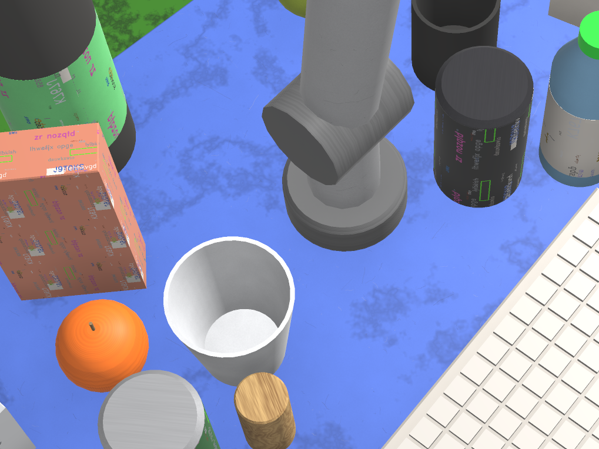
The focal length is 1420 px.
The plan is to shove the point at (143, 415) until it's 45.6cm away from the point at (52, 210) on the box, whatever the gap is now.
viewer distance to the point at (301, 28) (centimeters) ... 113.3
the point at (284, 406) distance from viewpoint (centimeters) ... 92
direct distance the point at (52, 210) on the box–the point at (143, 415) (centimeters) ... 15.3
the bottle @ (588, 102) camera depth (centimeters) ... 95
